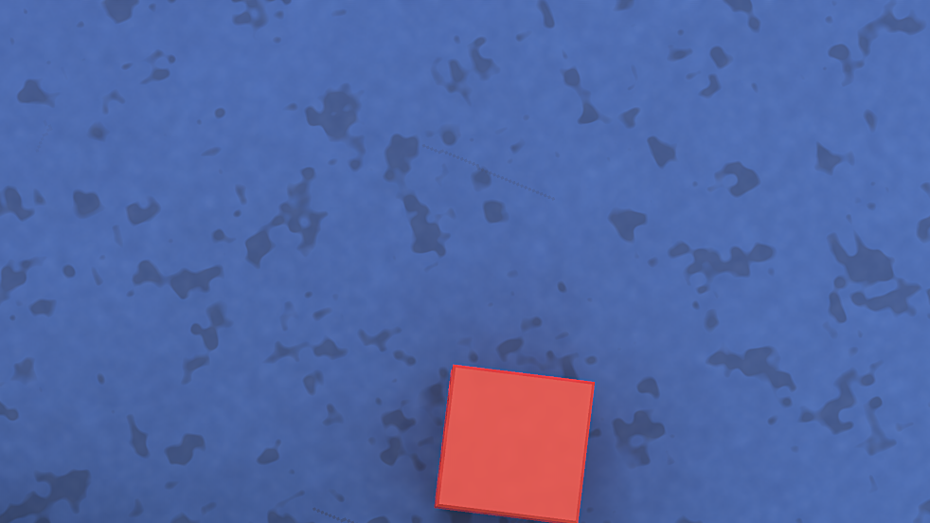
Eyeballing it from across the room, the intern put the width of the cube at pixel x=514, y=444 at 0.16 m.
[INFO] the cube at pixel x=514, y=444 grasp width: 0.03 m.
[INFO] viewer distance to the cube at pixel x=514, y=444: 0.59 m.
